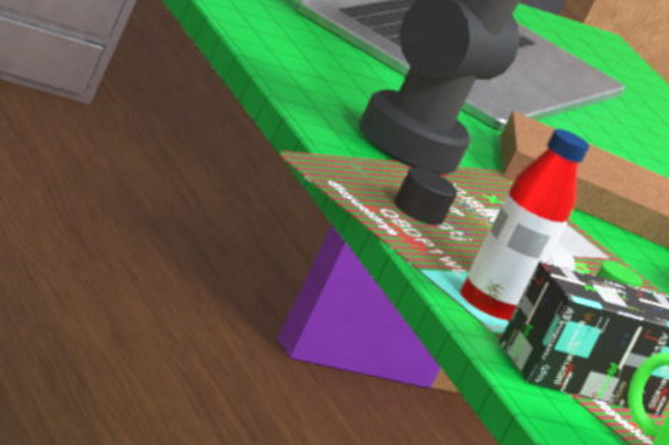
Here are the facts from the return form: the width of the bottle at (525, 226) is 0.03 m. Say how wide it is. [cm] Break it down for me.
Actual size = 3.0 cm (from the question)
So the width is 3.0 cm.
